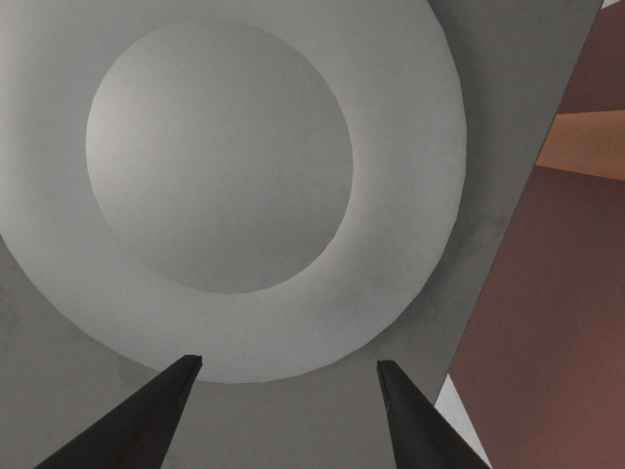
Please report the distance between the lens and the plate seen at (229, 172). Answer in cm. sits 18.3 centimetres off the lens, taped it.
18.3
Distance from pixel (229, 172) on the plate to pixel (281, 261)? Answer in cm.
5.4
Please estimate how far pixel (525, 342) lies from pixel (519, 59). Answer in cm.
68.4
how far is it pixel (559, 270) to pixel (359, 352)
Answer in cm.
61.2
